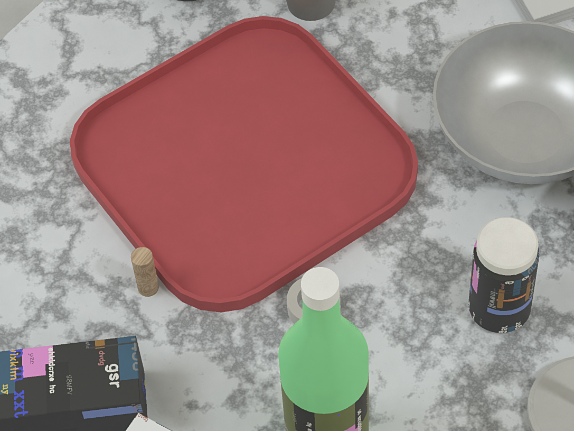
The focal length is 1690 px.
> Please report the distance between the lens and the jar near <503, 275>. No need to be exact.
Maybe 1.5m.
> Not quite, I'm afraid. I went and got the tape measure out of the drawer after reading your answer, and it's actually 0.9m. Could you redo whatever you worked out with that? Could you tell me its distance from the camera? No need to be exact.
From what you told me, 0.9m.
